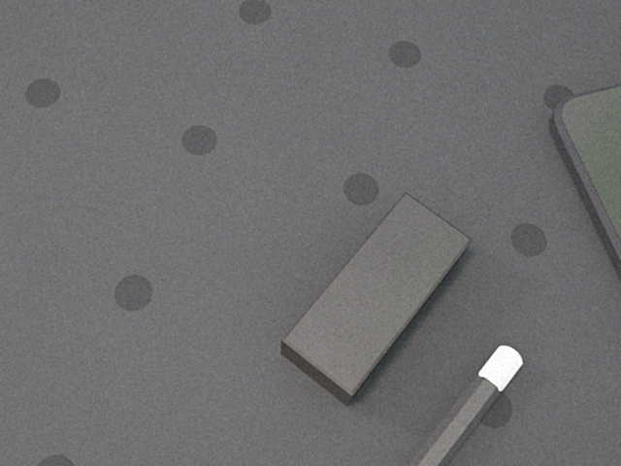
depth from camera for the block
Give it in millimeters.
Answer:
Around 213mm.
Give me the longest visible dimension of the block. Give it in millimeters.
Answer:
Around 59mm.
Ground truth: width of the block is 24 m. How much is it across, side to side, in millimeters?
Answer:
I think there's been a mix-up: it looks like 24mm, not 24 m.
